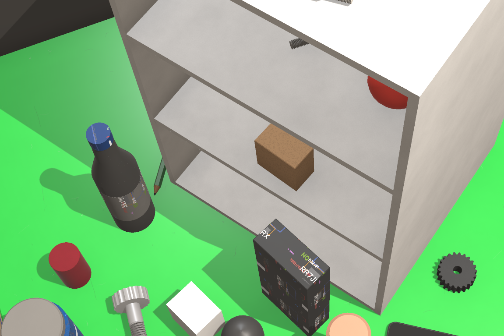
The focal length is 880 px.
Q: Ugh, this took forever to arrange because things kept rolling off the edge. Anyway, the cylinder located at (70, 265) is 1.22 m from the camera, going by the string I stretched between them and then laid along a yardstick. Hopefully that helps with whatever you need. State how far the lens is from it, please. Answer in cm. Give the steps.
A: Depth: about 122.0 cm (given)
There's nothing to calculate: the depth is 122.0 cm.
